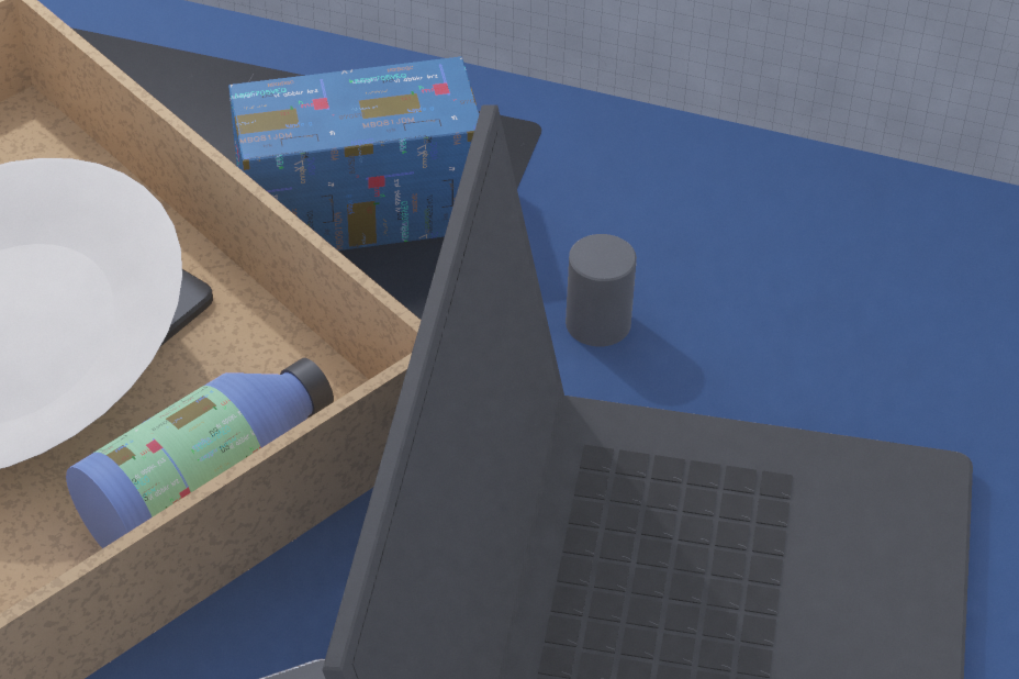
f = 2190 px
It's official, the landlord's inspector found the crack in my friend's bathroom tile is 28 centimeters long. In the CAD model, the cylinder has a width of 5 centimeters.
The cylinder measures 5 centimeters across.
